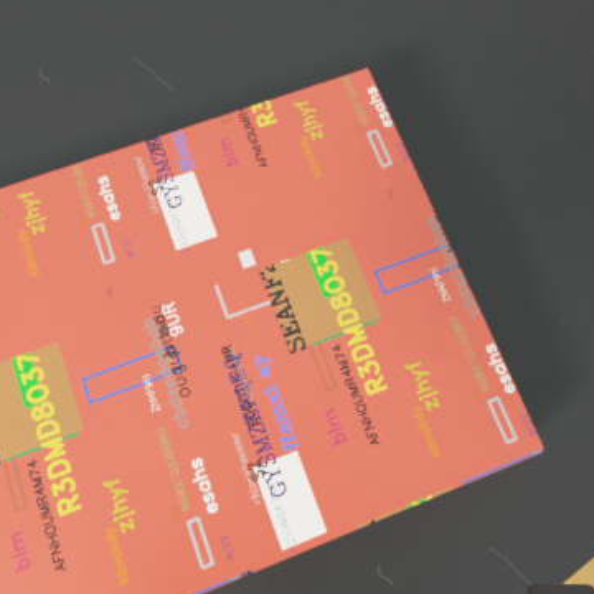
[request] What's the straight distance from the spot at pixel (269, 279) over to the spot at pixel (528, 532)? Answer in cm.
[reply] 11.6
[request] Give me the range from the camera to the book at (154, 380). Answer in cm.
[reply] 19.3
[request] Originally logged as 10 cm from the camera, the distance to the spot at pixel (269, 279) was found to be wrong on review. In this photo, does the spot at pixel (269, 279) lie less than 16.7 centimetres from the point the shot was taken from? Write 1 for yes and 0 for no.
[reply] 0
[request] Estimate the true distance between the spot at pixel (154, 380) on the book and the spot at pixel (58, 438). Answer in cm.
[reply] 3.2
